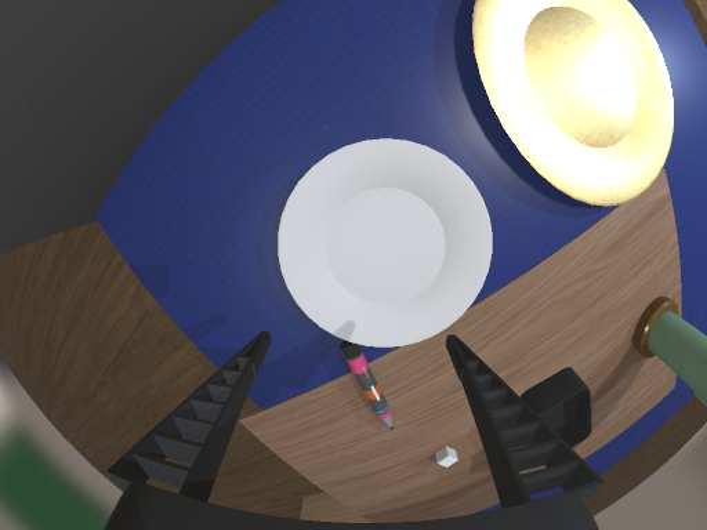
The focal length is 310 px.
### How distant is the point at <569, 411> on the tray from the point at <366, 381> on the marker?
about 0.306 m

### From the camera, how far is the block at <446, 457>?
about 0.33 m

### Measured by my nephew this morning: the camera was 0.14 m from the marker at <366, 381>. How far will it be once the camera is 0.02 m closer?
0.12 m

